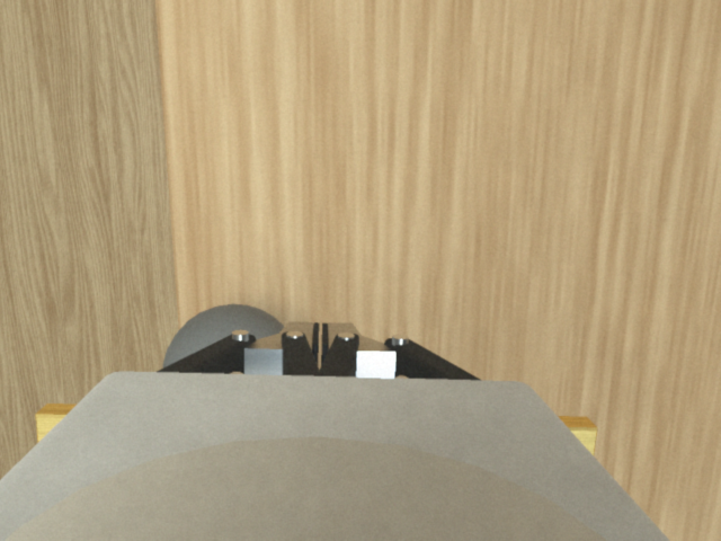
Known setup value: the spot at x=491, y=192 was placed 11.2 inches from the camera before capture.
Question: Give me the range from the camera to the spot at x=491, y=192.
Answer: It's 11.2 inches away.

